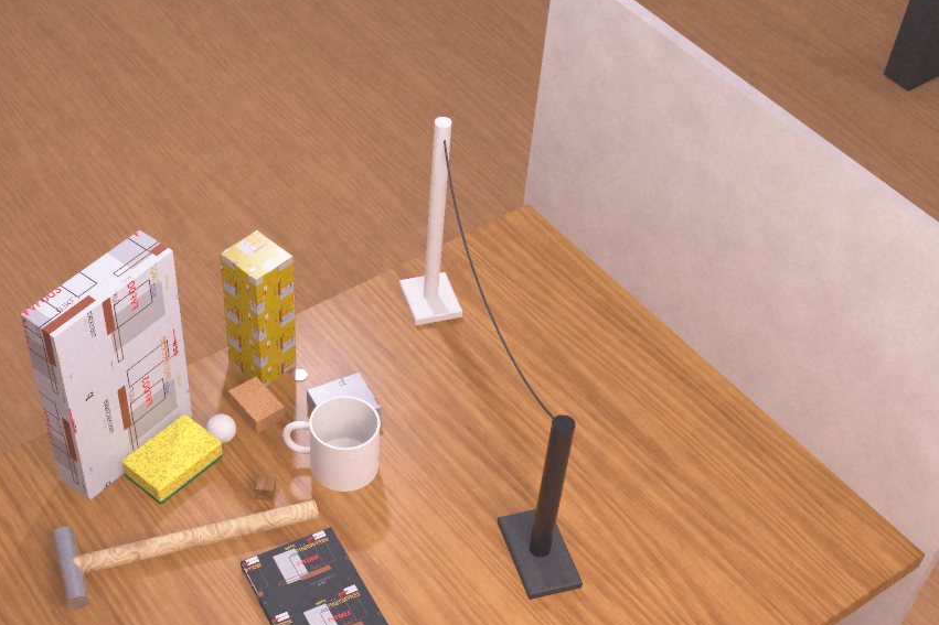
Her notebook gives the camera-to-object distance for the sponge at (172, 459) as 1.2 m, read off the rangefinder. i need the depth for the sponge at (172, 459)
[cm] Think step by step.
Depth ≈ 120.0 cm (your figure)
No estimate is needed, so the answer is 120.0 cm.
